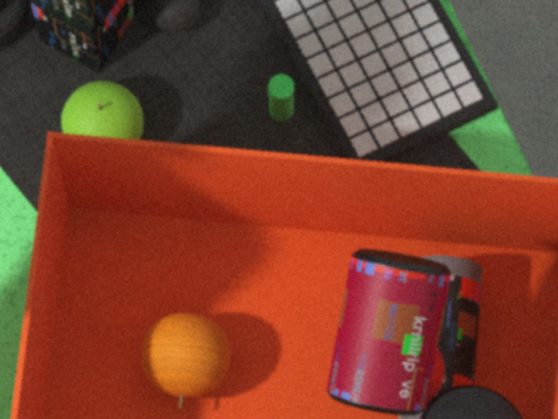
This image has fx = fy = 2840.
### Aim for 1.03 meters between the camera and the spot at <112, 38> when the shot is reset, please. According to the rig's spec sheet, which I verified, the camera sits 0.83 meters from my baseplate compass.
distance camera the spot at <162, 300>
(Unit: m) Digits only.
2.24

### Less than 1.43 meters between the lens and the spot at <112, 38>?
no

